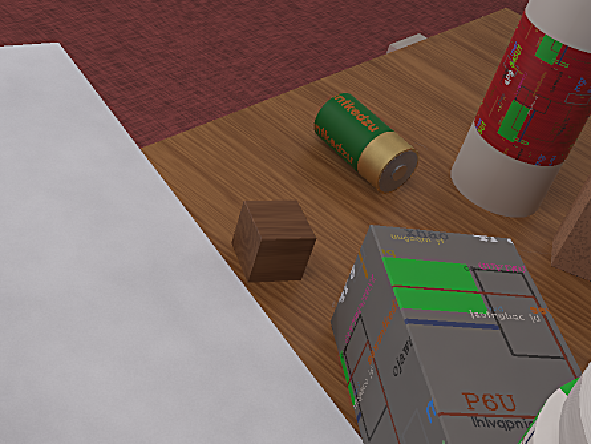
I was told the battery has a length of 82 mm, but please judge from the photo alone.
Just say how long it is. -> 68 mm
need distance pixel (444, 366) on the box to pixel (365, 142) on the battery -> 210 mm
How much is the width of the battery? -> 32 mm
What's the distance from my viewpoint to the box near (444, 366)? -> 333 mm
